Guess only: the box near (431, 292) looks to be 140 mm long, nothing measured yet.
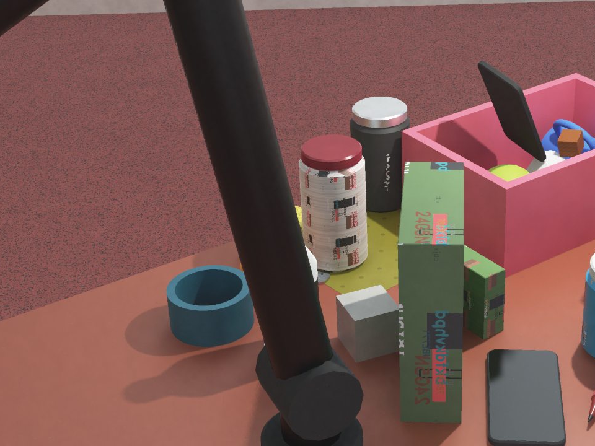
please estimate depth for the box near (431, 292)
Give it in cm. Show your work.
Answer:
Actual size: about 26.4 cm
Endpoints: (431, 162), (431, 422)
Size in the image = 422 - 162 = 260 px
Focal length: about 1240 px
Depth = focal length * actual size / size in the image = 1240 * 26.4 / 260 = 125.9 cm
